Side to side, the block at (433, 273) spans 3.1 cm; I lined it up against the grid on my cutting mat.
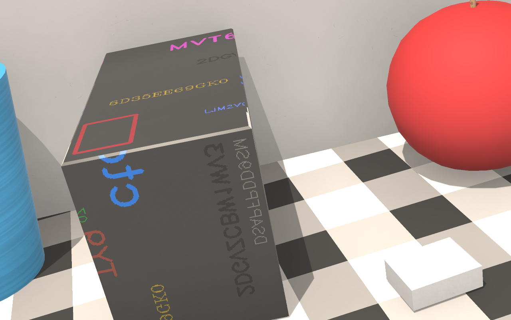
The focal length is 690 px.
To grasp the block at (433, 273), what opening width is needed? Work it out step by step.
Physical span: about 3.1 cm, as given
So the width is 3.1 cm.
